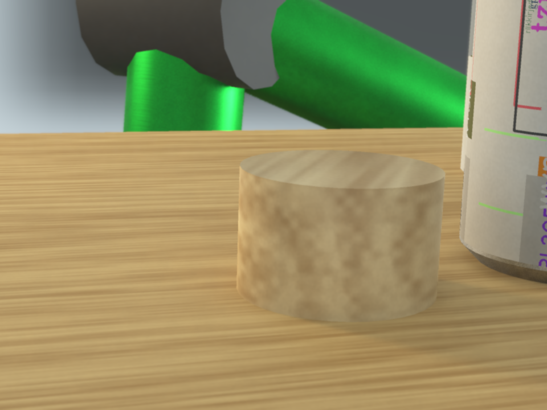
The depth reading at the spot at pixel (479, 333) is 0.206 m.
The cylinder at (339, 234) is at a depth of 0.206 m.
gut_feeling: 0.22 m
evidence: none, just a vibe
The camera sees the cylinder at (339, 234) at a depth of 0.206 m.
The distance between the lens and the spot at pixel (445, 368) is 0.187 m.
